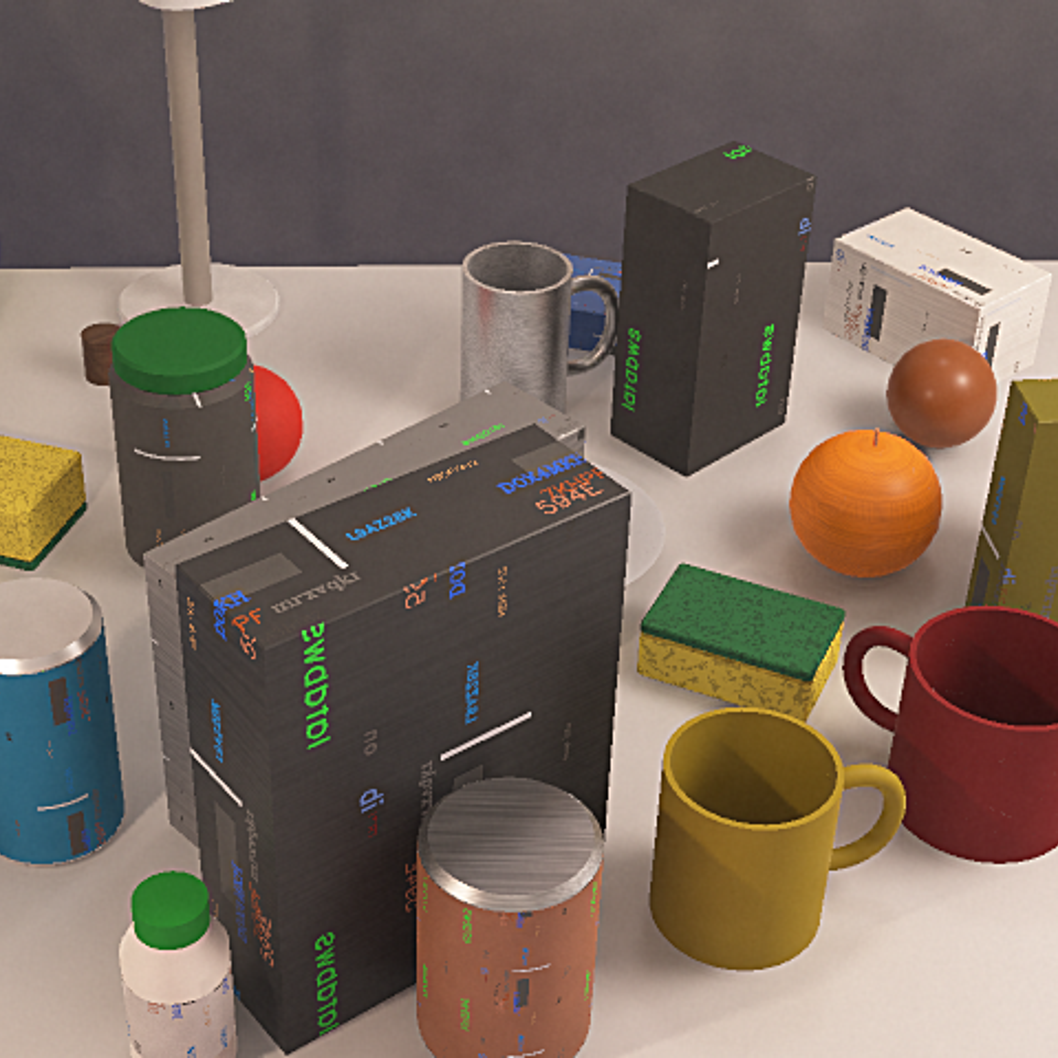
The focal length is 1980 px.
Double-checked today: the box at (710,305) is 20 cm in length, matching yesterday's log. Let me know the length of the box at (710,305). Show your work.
Physical span = 20.0 cm (given)
No estimate is needed, so the answer is 20.0 cm.
